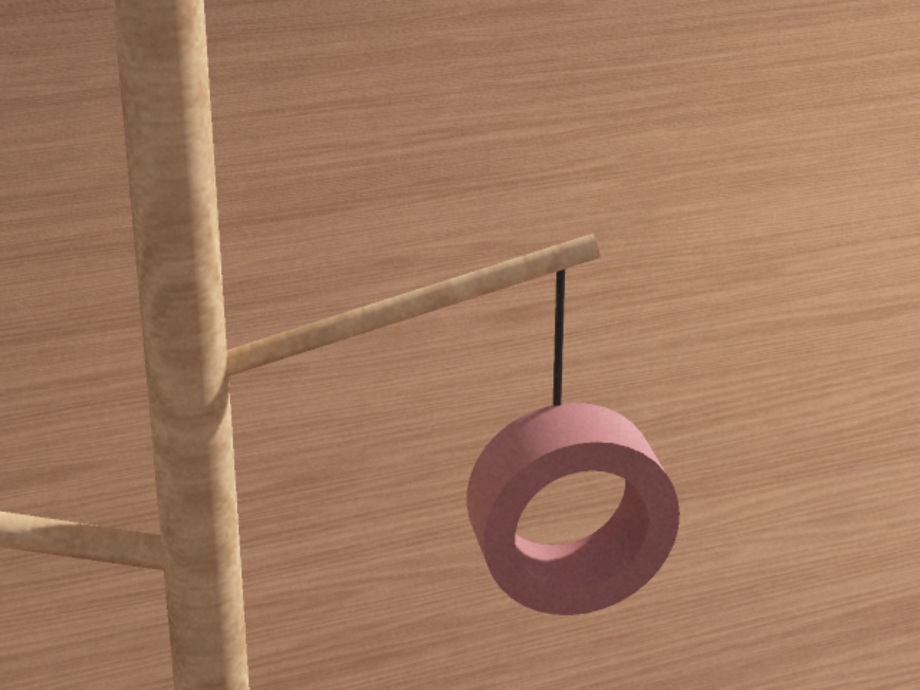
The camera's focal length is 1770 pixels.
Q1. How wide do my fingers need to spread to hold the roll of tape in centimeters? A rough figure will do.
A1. 5 cm

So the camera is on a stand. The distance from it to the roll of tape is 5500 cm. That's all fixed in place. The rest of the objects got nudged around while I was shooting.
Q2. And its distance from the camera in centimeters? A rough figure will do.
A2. 5500 cm can't be right. It looks like about 43 cm.

